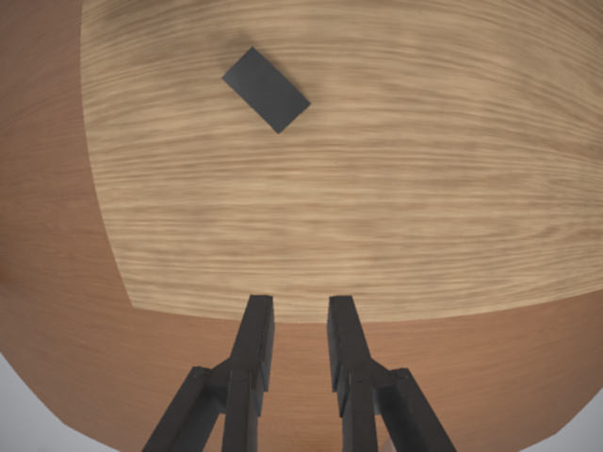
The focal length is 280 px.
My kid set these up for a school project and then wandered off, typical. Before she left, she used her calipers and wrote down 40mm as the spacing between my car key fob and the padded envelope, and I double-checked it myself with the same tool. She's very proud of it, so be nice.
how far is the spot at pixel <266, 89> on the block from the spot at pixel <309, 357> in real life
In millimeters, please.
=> 1323 mm
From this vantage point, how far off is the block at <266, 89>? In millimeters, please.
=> 178 mm
